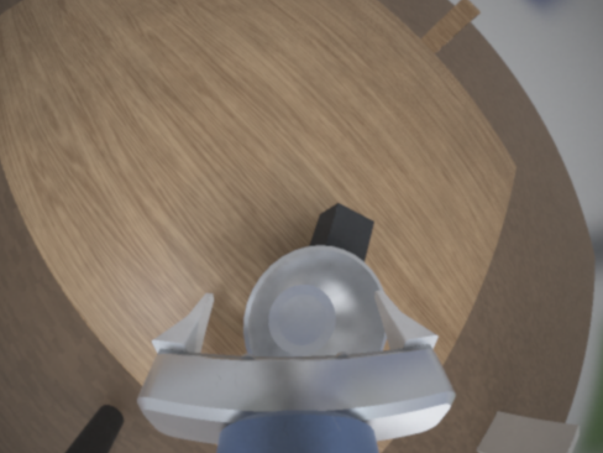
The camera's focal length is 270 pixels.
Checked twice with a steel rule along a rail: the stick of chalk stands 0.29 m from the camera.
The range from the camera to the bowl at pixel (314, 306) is 0.22 m.
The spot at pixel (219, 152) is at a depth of 0.22 m.
